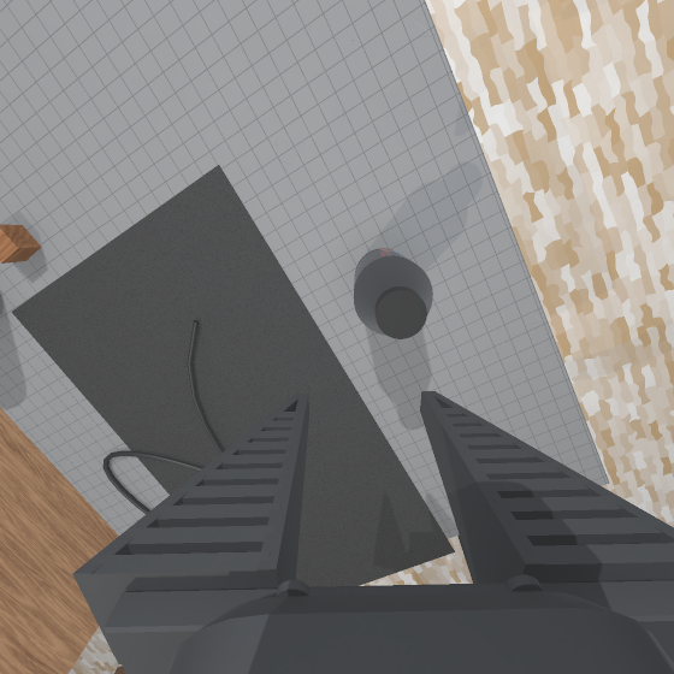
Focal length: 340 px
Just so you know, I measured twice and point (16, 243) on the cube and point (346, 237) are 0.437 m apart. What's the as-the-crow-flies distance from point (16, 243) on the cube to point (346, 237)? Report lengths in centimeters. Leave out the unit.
43.7
